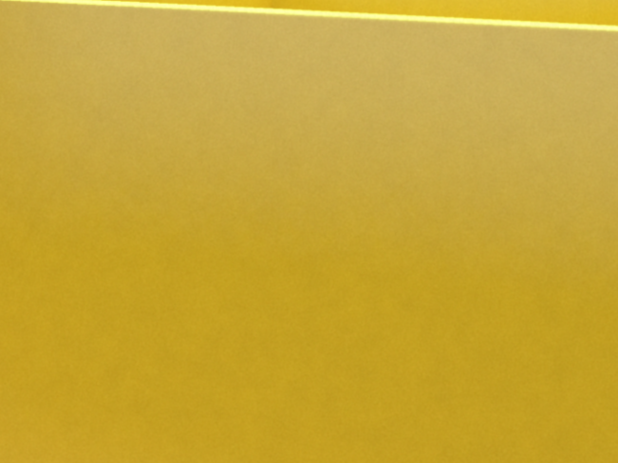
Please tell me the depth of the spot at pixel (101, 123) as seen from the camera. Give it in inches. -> That's 6.7 inches.
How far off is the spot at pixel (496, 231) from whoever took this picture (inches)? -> Around 6.4 inches.
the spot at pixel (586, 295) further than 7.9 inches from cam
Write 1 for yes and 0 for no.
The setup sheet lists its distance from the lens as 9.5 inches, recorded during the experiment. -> 1
